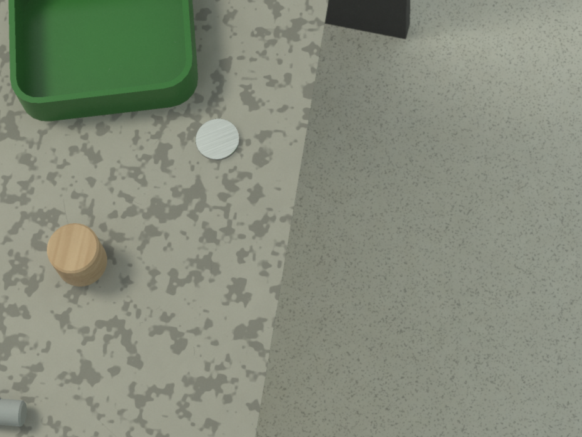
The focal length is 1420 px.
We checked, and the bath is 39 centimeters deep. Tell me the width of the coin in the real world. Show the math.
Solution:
Distance ≈ 78.1 cm
Edge pixels: (202, 124), (232, 154)
Apparent size = √((232 - 202)² + (154 - 124)²) = 42 px
True size = distance × apparent size / focal length = 78.1 × 42 / 1420 = 2.3 cm
